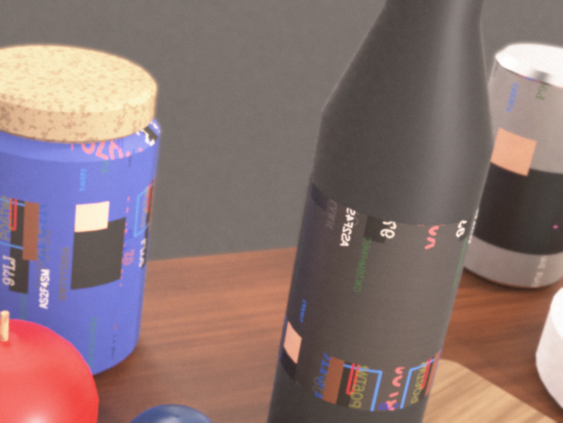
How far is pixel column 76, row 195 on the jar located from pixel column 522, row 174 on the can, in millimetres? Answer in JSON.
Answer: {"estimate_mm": 248}
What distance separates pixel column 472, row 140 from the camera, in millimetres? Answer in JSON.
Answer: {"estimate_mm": 313}
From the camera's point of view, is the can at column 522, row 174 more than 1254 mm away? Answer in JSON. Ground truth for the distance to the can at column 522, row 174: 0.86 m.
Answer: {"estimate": false}
